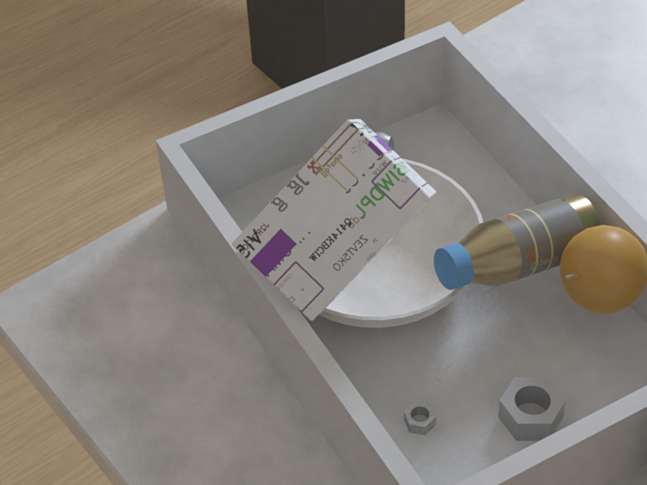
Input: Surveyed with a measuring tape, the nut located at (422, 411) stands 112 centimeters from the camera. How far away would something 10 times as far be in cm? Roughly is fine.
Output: 1120 centimeters
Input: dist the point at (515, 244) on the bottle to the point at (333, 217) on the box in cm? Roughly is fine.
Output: 15 centimeters
